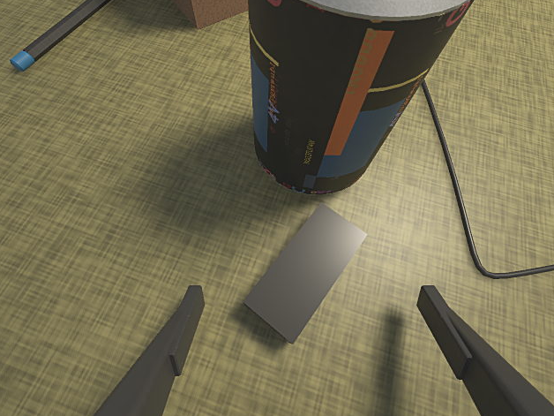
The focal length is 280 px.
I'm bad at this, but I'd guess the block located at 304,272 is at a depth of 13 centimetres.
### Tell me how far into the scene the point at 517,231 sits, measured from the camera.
16.6 centimetres

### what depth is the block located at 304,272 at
13.6 centimetres

